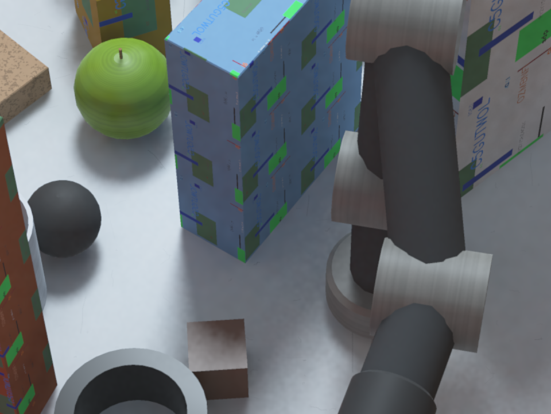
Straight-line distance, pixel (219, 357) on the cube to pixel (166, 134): 0.23 m.
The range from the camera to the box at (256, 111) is 1.25 m.
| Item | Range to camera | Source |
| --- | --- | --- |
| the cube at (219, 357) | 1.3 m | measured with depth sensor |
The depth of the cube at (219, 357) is 1.3 m.
